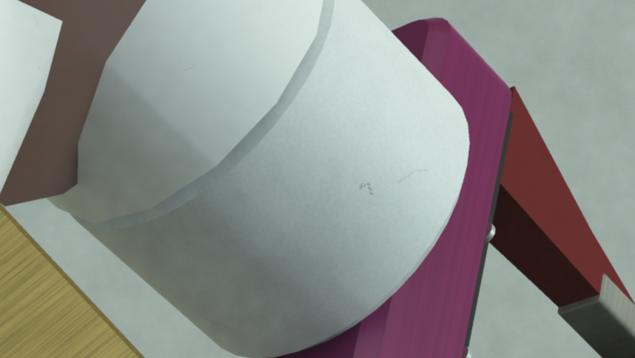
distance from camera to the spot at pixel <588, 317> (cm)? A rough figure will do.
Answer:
57 cm
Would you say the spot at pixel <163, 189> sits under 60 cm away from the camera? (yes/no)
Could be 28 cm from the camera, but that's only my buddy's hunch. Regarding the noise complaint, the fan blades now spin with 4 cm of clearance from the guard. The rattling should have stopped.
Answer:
yes
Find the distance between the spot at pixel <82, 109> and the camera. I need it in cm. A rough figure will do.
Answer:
44 cm
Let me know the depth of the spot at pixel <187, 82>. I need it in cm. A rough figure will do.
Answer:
44 cm
